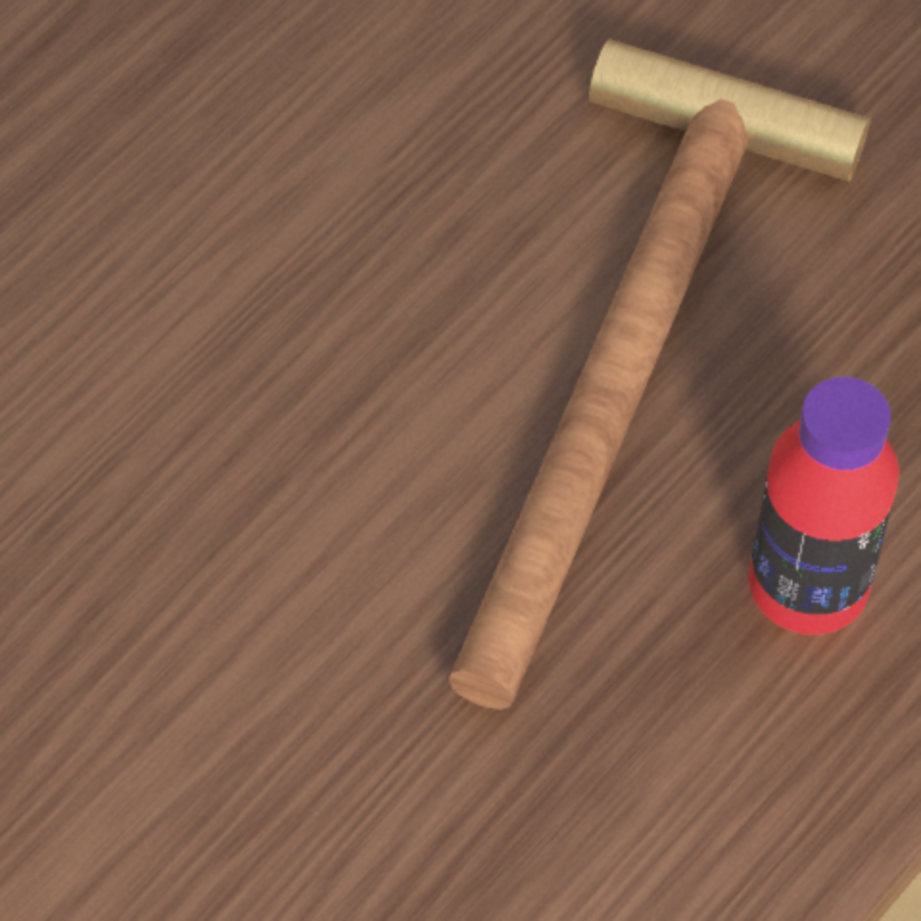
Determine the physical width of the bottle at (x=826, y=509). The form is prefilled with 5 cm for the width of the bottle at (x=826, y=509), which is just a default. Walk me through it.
Depth ≈ 117.2 cm
Edge pixels: (764, 493), (888, 517)
Size in the image = √((888 − 764)² + (517 − 493)²) = 126 px
Focal length ≈ 3320 px
Actual size = depth × size in the image / focal length = 117.2 × 126 / 3320 = 4.4 cm
